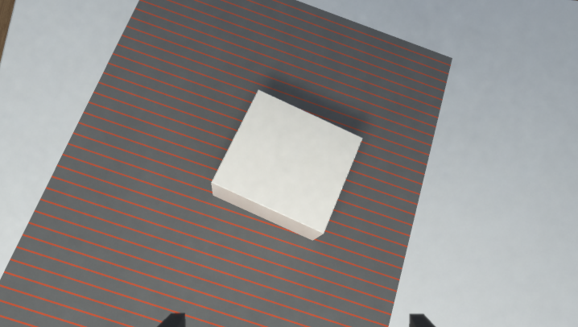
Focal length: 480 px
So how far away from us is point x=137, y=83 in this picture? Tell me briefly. It's about 17.3 inches away.
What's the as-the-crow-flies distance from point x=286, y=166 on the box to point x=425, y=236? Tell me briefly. approx 6 inches
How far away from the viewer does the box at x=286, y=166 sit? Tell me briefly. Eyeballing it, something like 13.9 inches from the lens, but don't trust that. Roughly 15.1 inches from the viewpoint.
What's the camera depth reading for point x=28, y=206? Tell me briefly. Close to 15.7 inches.
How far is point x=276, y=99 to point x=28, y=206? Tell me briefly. It's about 8.8 inches.
